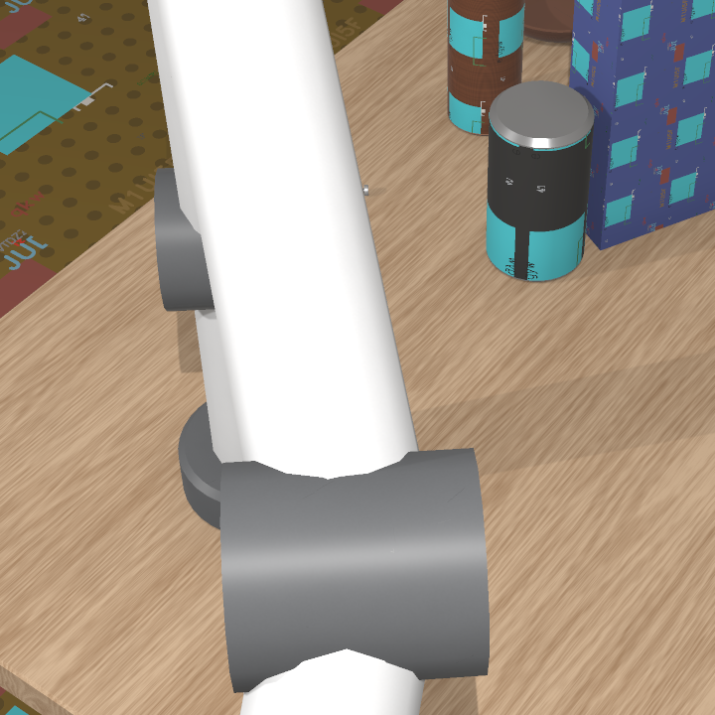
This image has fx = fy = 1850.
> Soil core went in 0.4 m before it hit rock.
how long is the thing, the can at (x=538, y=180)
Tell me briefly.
Looks like 0.132 m.
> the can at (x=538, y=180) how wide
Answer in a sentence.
My estimate is 0.064 m.
